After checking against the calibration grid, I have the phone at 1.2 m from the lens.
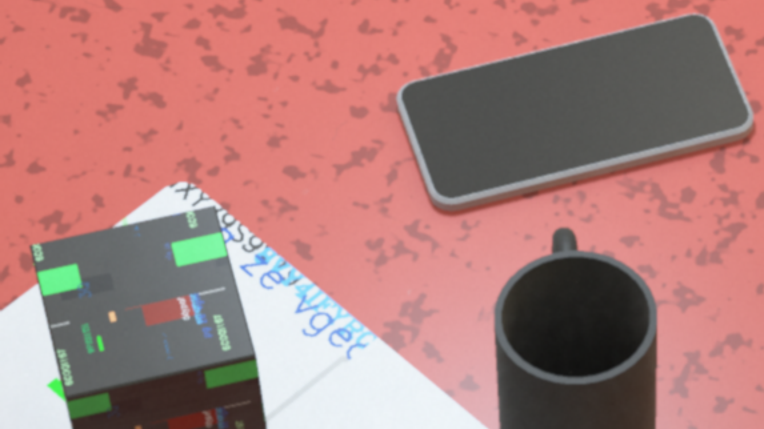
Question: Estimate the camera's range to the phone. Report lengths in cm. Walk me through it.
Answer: Distance from the camera = 120.0 cm (as stated)
So the depth is 120.0 cm.
